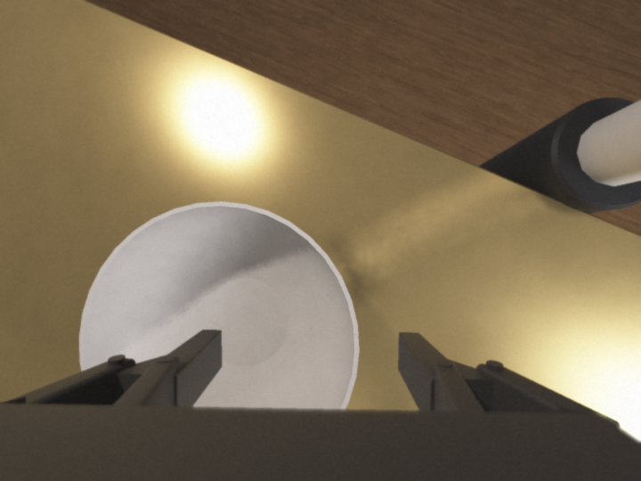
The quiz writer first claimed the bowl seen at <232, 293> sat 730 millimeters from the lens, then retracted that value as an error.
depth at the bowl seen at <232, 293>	268 millimeters
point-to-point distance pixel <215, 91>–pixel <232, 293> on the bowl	185 millimeters
